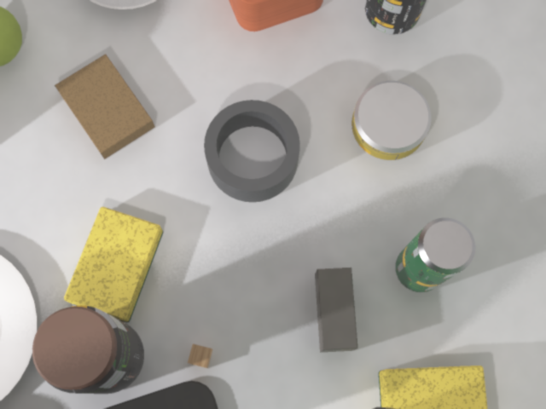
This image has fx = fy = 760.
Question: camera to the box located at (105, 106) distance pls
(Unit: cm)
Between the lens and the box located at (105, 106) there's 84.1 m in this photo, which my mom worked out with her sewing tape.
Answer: I think there's been a mix-up: it looks like 84.1 centimetres, not 84.1 m.

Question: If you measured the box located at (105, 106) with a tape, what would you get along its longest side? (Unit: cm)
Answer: 10.1 centimetres

